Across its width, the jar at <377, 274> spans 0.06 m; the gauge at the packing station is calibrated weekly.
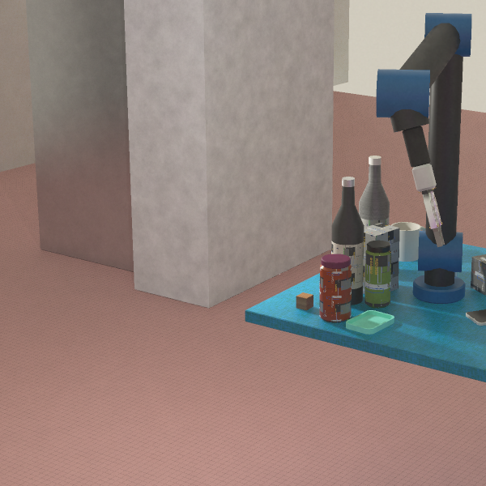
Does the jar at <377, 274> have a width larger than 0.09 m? No
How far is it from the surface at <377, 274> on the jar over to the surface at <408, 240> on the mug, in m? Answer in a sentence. In the real scene, the surface at <377, 274> on the jar and the surface at <408, 240> on the mug are separated by 0.37 m, point to point.
